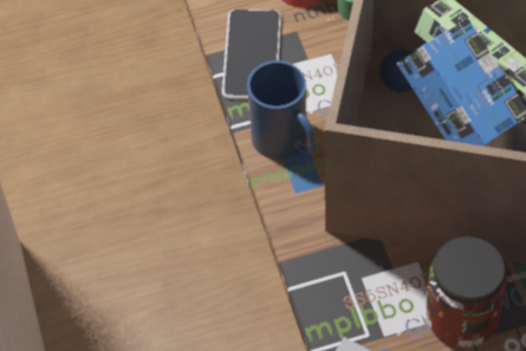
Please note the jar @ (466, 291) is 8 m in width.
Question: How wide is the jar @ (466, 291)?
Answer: 8 m can't be right. It looks like about 8 cm.

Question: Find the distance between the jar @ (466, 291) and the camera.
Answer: 159 cm

